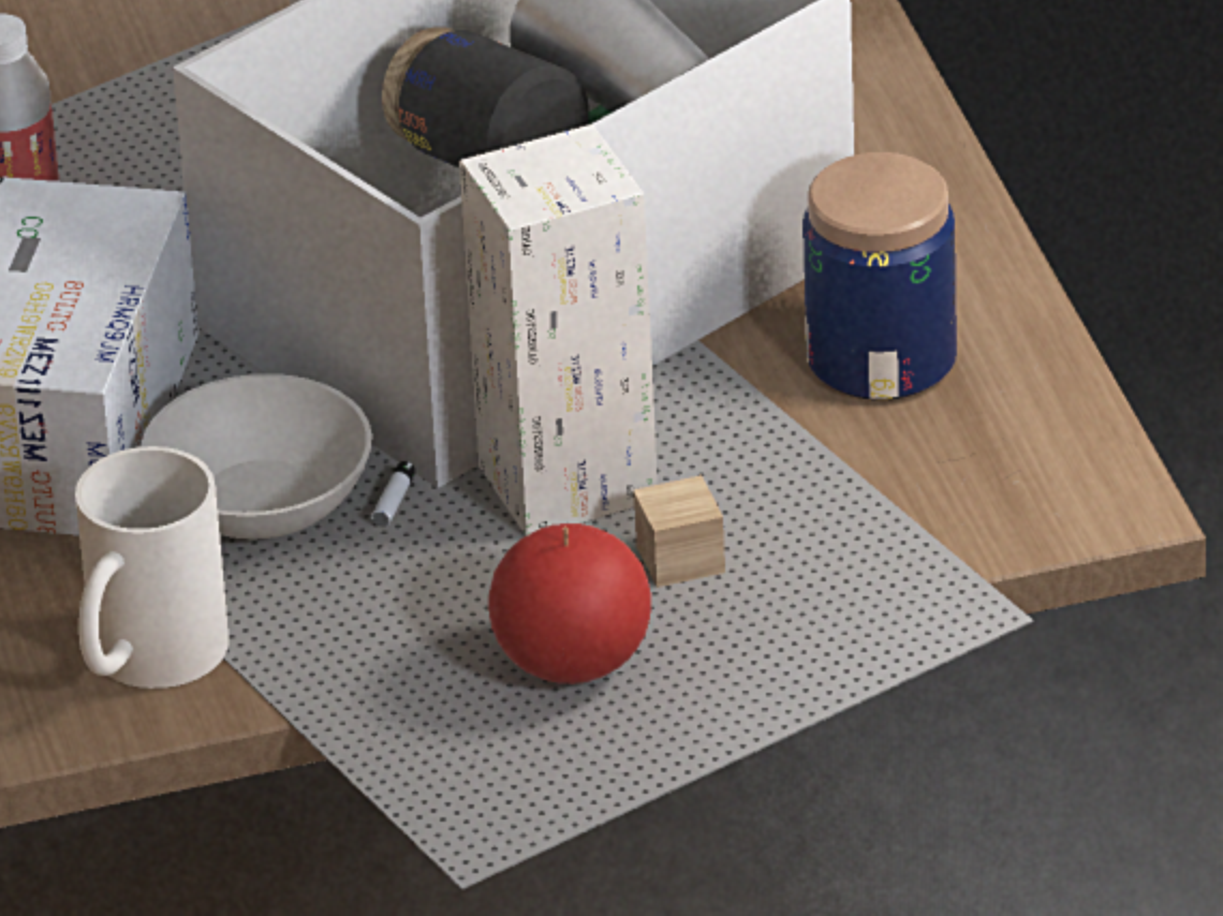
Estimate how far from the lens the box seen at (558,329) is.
about 3.79 m
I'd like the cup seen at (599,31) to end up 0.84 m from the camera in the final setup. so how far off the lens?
about 3.95 m
